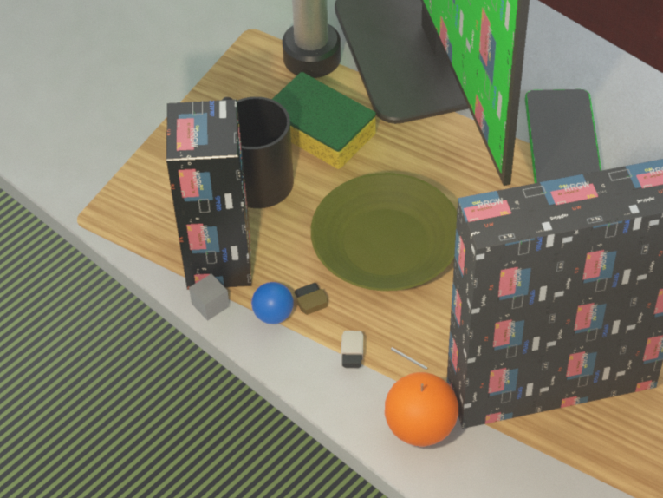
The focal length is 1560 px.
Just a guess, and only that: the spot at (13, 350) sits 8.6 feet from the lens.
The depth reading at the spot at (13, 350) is 7.7 feet.
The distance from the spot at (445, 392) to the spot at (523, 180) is 1.1 feet.
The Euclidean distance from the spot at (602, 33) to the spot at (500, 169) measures 1.7 feet.
